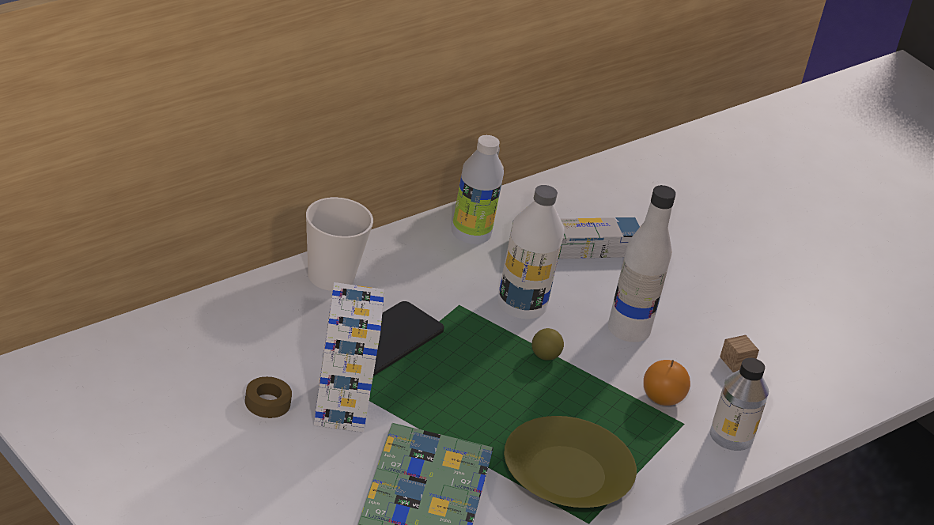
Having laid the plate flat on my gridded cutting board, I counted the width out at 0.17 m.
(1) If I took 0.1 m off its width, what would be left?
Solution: 0.07 m
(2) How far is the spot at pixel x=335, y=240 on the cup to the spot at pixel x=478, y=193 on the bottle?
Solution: around 0.26 m
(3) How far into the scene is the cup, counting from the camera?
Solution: around 2.86 m
